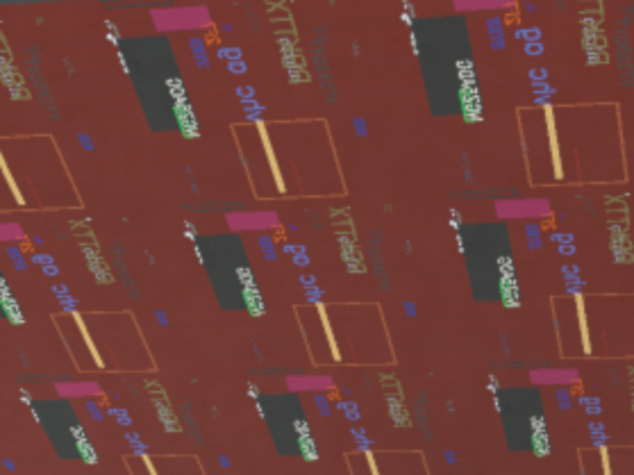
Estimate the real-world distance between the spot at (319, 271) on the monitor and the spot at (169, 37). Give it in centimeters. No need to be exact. 14 cm or so.
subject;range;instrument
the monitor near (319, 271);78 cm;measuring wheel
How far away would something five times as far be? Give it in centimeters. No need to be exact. It works out to 390 cm.
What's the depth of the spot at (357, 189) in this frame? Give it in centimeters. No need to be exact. 74 cm.
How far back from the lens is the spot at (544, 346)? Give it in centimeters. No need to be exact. Depth: 80 cm.
